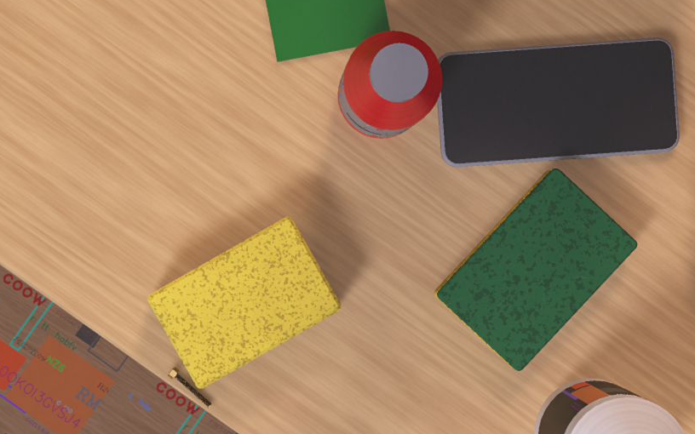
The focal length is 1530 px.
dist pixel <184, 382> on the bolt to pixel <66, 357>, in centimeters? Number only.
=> 75.3
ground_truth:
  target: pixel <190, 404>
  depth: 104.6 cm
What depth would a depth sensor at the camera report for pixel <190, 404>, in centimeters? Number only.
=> 104.6
